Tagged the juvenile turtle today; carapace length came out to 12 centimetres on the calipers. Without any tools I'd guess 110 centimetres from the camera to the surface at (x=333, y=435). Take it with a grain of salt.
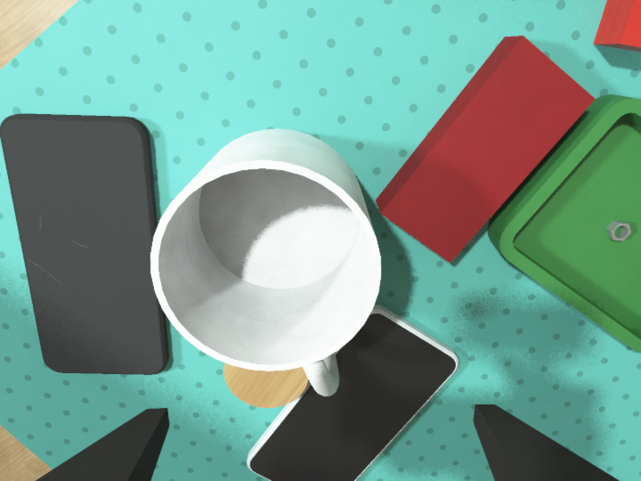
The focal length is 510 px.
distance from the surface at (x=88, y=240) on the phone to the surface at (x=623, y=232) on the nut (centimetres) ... 28.4
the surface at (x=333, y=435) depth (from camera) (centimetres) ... 31.3
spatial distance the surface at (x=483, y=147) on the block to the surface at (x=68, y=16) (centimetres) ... 20.3
